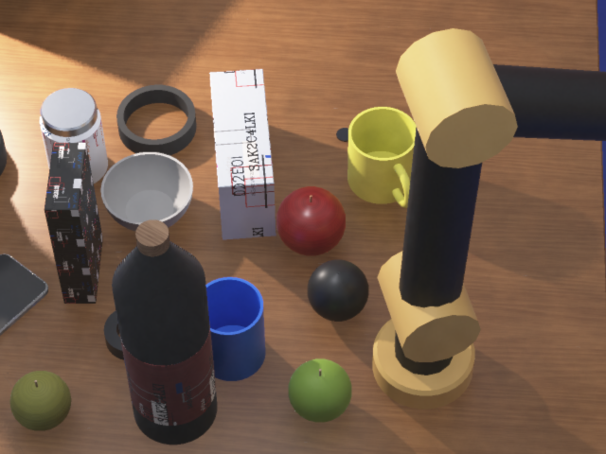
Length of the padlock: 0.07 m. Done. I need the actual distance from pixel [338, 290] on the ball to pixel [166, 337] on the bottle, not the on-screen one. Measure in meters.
About 0.27 m

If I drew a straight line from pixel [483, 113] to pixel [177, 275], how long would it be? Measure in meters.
About 0.33 m

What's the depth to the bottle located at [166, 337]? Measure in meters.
About 1.61 m

